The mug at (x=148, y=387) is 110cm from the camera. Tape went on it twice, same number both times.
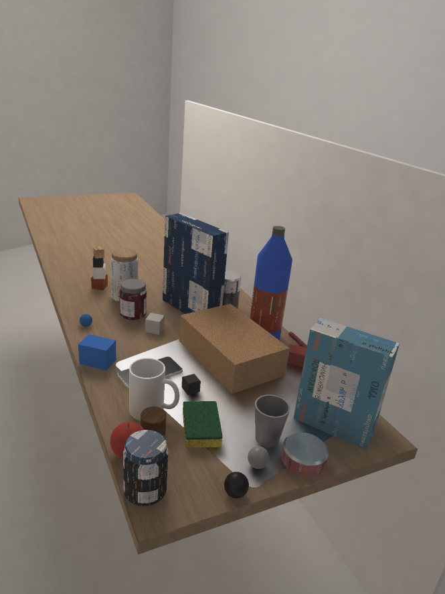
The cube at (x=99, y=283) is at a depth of 172.7cm.
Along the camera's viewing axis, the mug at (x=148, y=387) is 110cm out.
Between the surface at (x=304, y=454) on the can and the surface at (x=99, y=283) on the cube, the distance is 100.2cm.
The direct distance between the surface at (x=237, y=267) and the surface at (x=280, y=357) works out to 125.4cm.
